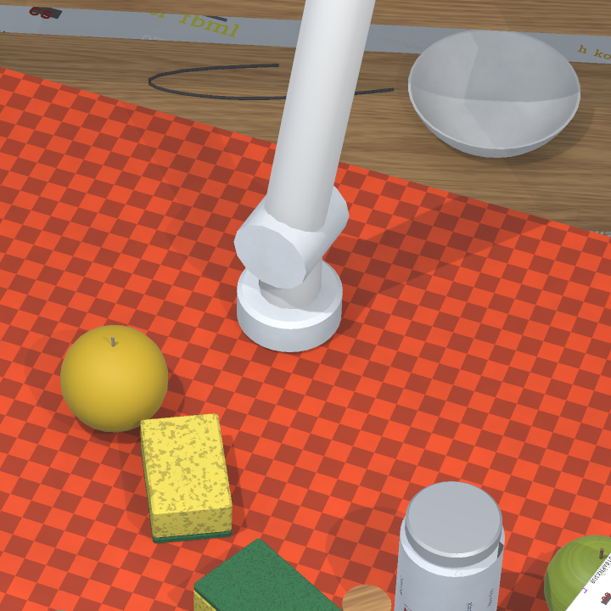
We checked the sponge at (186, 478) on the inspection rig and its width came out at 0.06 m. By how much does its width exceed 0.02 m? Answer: It works out to 0.04 m.
